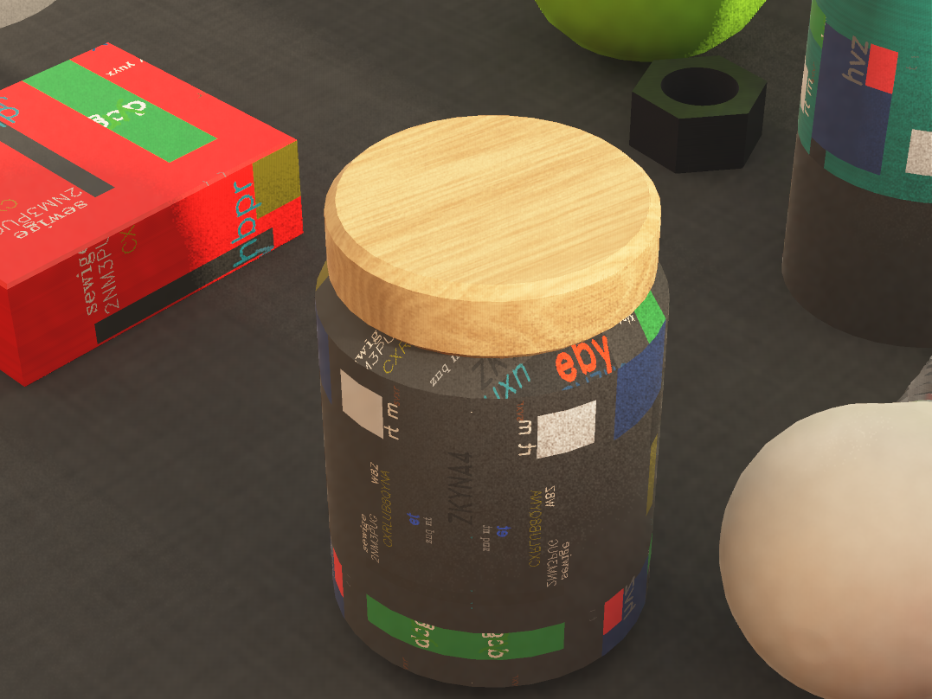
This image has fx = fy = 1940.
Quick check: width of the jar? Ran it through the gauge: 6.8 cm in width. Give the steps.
True size: about 6.8 cm (from the question)
There's nothing to calculate: the width is 6.8 cm.
